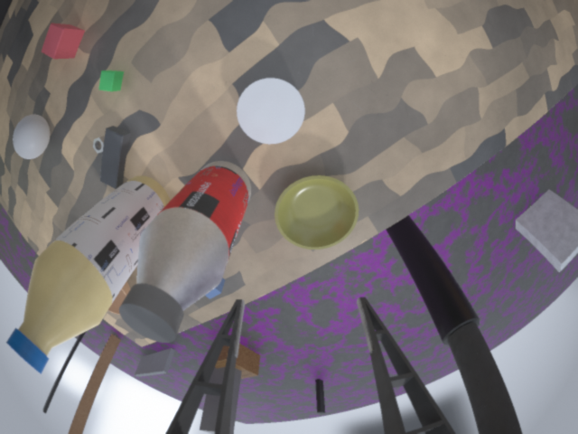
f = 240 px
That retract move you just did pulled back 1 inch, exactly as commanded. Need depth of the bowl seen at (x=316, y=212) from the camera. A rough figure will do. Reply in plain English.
The bowl seen at (x=316, y=212) is at a depth of 9 inches.
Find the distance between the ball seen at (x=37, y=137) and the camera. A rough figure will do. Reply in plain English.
Measured from the camera, the ball seen at (x=37, y=137) is 6 inches away.
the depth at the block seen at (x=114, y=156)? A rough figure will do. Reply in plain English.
The scene depth at the block seen at (x=114, y=156) is 7 inches.
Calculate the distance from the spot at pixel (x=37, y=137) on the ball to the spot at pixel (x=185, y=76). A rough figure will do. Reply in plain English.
The distance from the spot at pixel (x=37, y=137) on the ball to the spot at pixel (x=185, y=76) is 8 inches.
